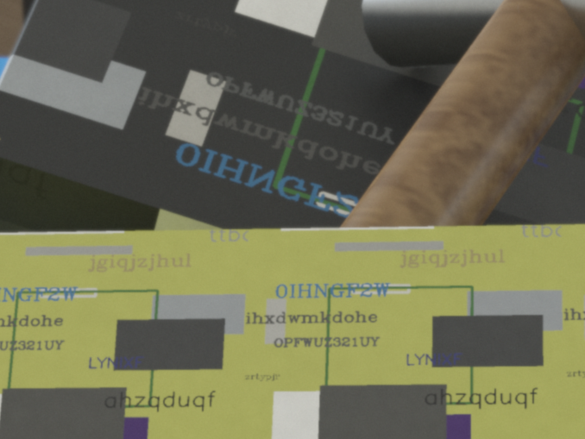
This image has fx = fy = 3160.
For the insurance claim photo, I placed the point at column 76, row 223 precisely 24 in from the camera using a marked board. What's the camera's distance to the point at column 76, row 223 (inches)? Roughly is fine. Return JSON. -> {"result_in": 24}
